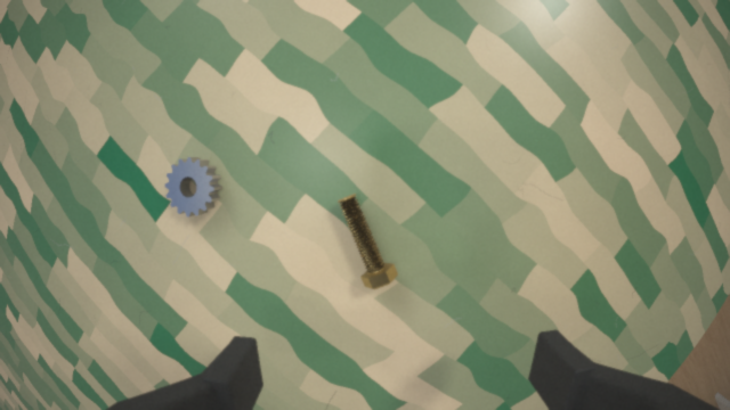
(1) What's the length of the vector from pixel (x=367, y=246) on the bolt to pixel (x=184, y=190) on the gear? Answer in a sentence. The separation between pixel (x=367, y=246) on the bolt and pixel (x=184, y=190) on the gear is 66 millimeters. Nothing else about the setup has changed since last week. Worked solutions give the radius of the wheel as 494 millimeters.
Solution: The 3D distance between pixel (x=367, y=246) on the bolt and pixel (x=184, y=190) on the gear comes to 66 millimeters.
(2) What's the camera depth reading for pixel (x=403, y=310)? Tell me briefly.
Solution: Pixel (x=403, y=310) is at a depth of 114 millimeters.
